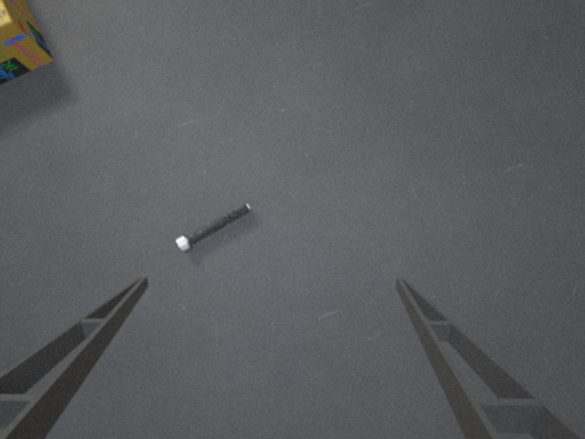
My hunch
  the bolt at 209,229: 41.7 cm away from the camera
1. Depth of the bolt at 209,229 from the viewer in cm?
21.6 cm
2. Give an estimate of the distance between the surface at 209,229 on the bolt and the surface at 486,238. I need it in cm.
19.5 cm
